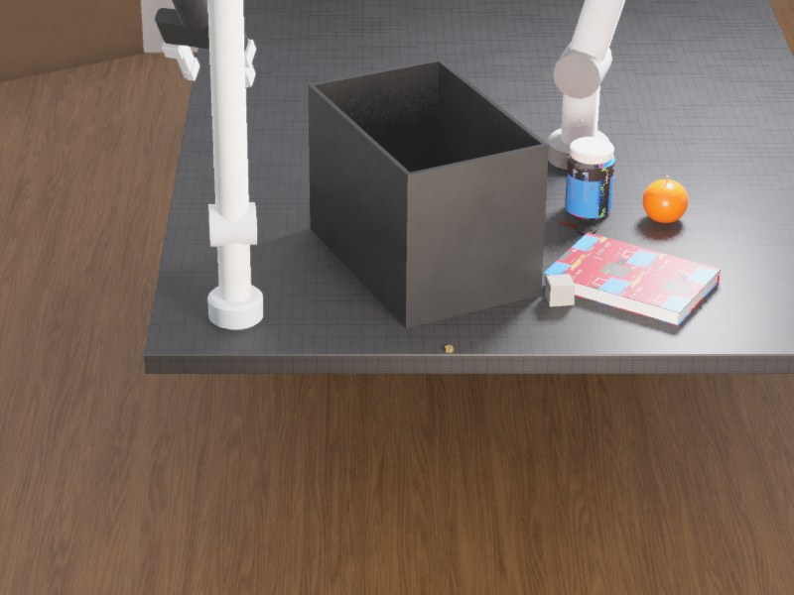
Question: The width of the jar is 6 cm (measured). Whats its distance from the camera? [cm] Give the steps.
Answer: True size = 6.0 cm (given)
Edge pixels: (567, 176), (613, 180)
Size in the image = √((613 - 567)² + (180 - 176)²) = 46 px
Focal length ≈ 2050 px
Distance = focal length × true size / size in the image = 2050 × 6.0 / 46 = 267.4 cm
